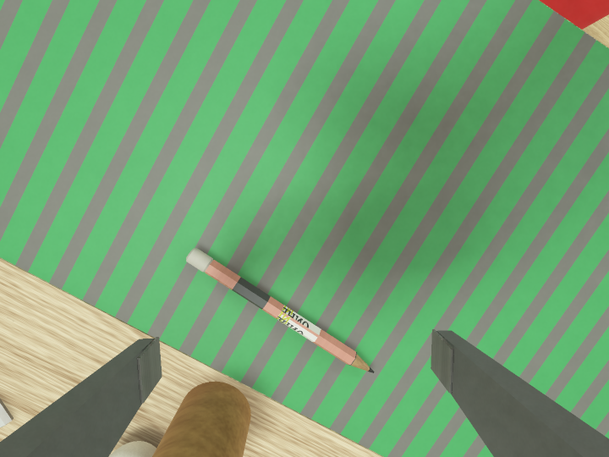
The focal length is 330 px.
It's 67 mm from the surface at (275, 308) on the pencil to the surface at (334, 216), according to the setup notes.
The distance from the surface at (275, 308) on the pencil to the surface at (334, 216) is 67 mm.
